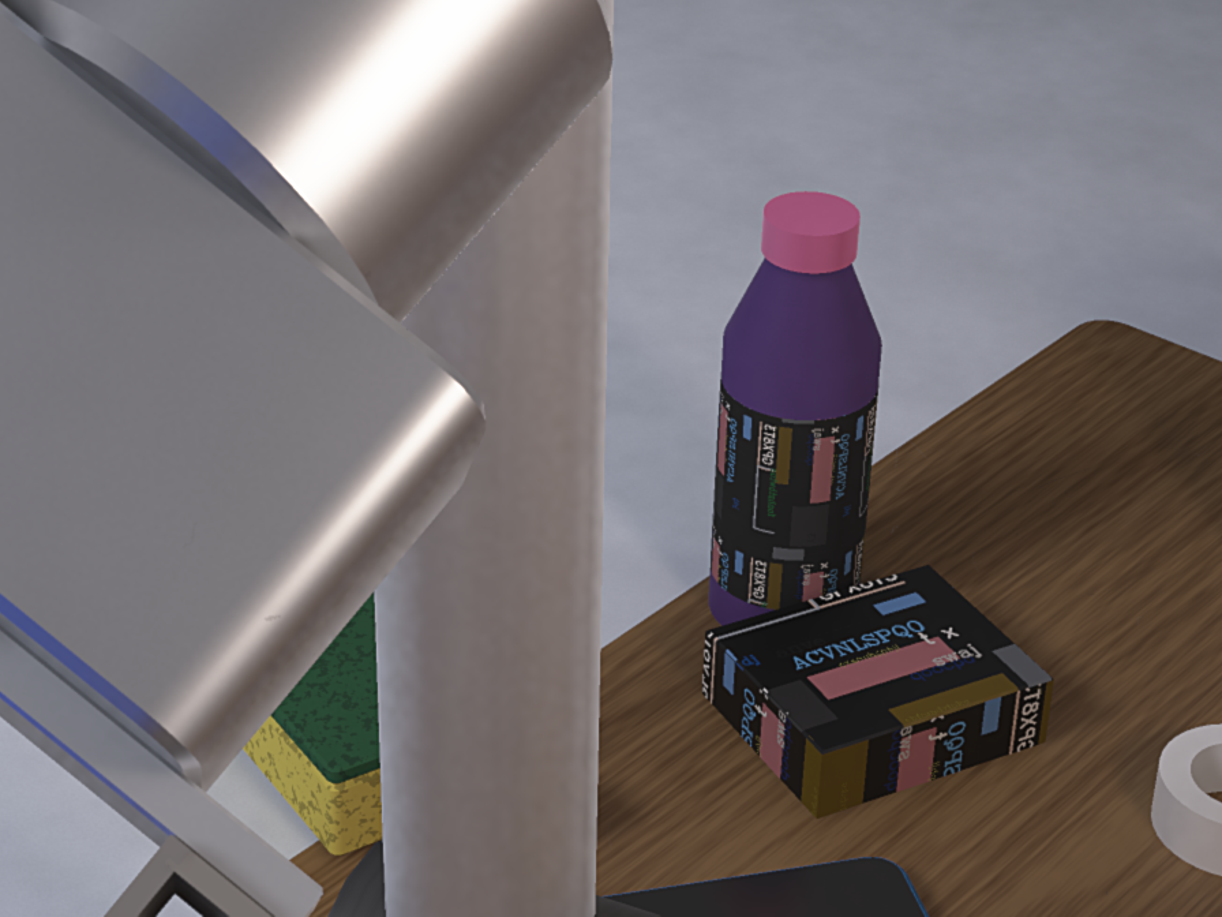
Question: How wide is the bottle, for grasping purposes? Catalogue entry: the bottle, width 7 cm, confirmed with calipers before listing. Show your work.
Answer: Real size = 7.0 cm, as given
No estimate is needed, so the answer is 7.0 cm.
